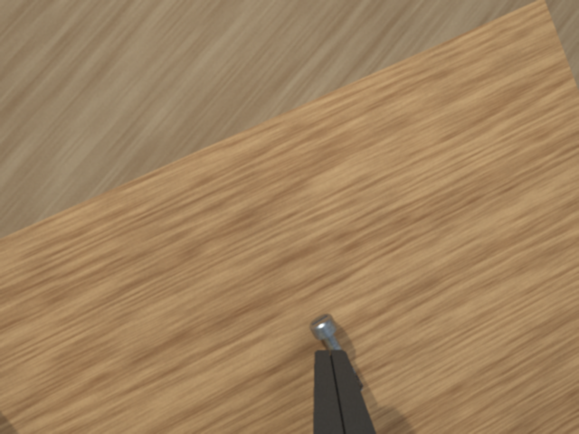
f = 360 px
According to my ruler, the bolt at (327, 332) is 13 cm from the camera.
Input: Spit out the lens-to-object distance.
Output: 13 cm
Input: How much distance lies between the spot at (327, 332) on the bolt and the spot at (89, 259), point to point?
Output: 8.8 cm
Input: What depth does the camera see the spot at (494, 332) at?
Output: 15.1 cm
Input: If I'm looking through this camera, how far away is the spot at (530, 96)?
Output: 14.9 cm
